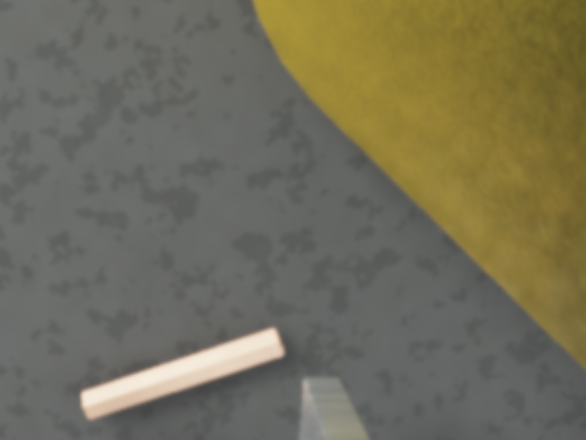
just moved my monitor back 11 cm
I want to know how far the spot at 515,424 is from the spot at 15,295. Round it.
9 cm

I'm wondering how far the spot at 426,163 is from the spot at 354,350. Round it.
9 cm

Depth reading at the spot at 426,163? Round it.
5 cm

